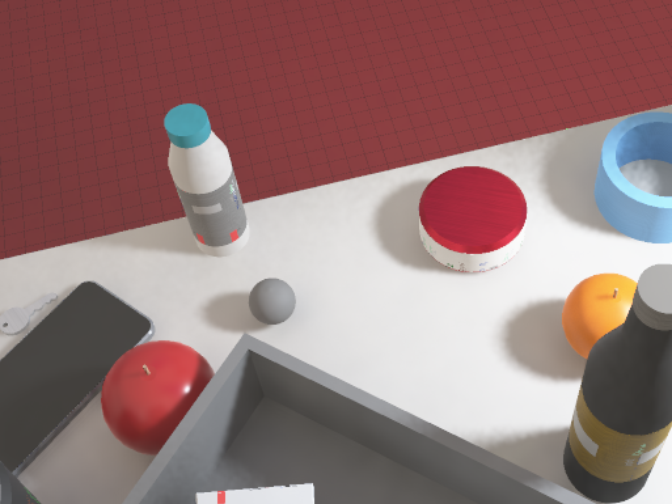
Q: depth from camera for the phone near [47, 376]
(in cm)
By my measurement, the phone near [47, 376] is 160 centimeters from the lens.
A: 160
